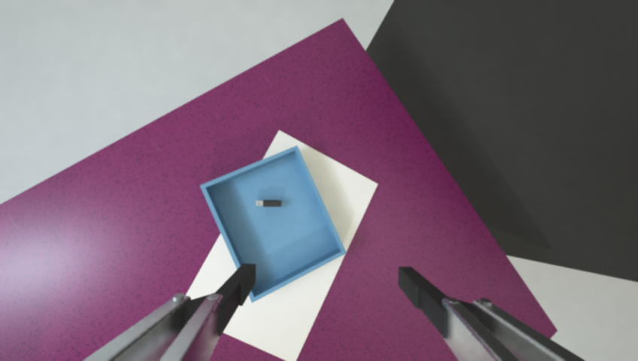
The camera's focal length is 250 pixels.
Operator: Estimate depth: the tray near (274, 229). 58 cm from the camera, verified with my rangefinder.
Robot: 58 cm.
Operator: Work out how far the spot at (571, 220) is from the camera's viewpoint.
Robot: About 74 cm.
